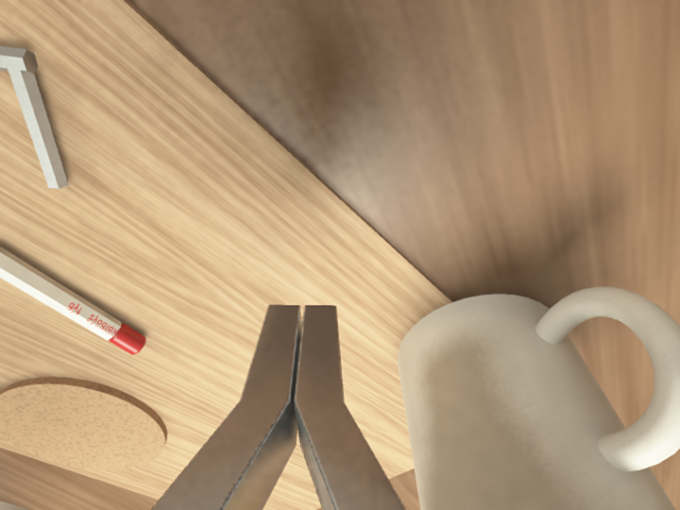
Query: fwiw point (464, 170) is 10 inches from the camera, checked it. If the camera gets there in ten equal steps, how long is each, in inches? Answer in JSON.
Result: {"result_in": 1}
